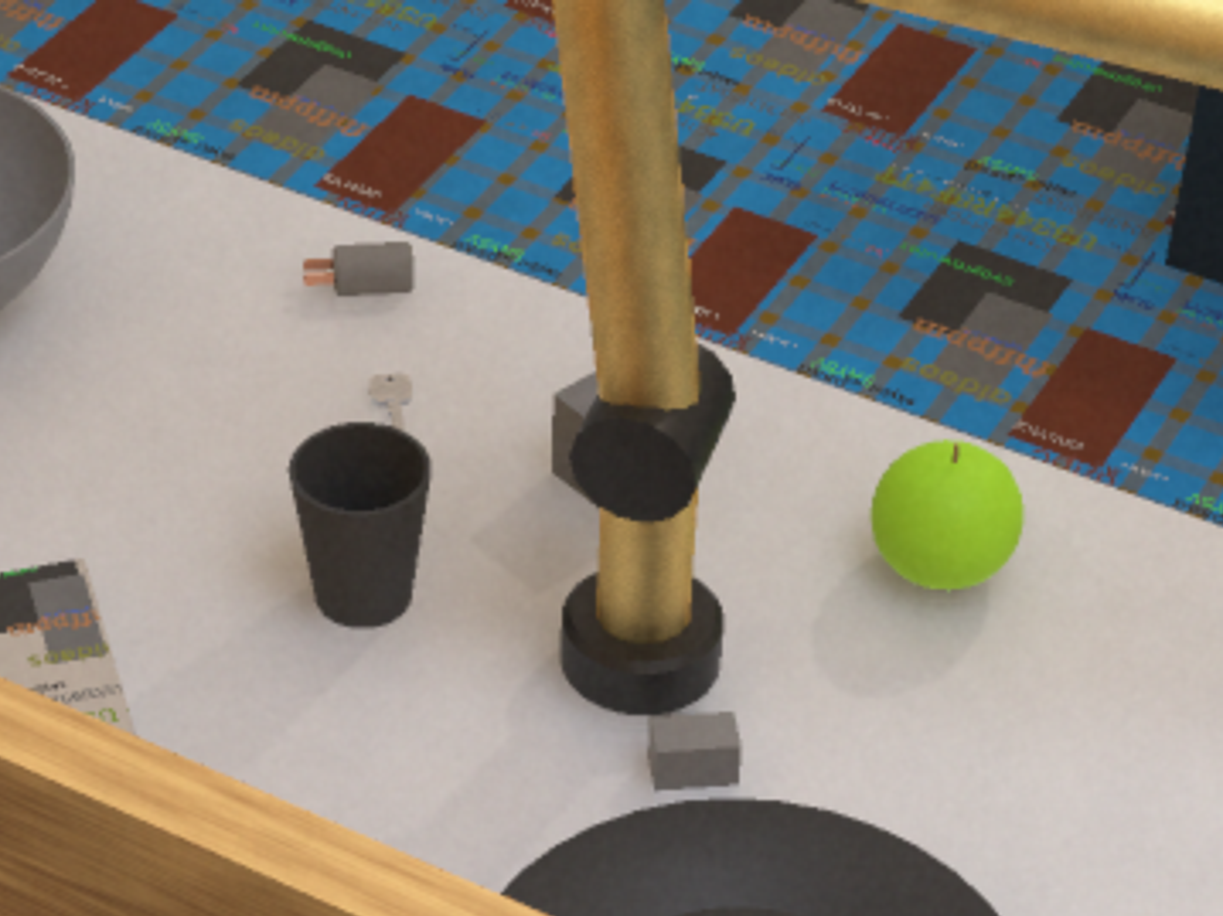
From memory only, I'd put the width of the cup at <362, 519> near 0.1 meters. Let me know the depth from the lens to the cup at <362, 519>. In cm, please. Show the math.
True size ≈ 5.5 cm
Edges: (301, 526), (420, 526)
Size in the image = 420 − 301 = 119 px
Focal length ≈ 3320 px
Depth = focal length × true size / size in the image = 3320 × 5.5 / 119 = 153.4 cm
